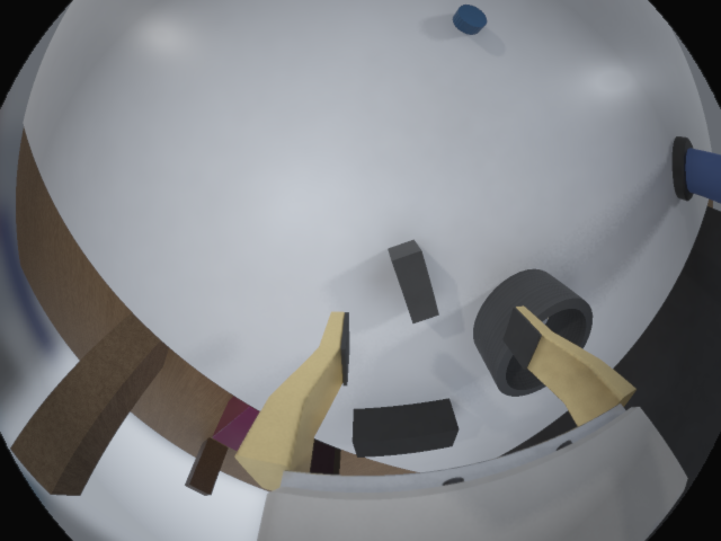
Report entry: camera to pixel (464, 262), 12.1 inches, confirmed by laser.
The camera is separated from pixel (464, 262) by 12.1 inches.
